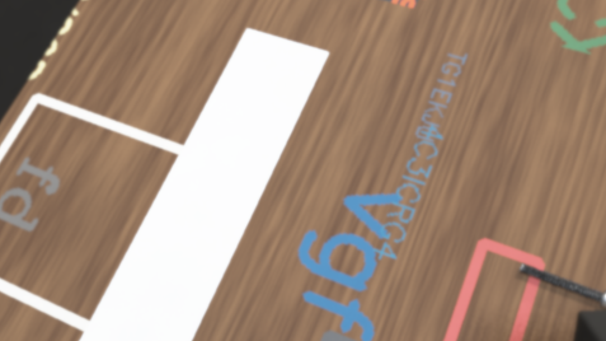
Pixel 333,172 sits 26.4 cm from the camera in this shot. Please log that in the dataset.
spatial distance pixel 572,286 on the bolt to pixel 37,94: 27 cm
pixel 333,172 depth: 26.4 cm
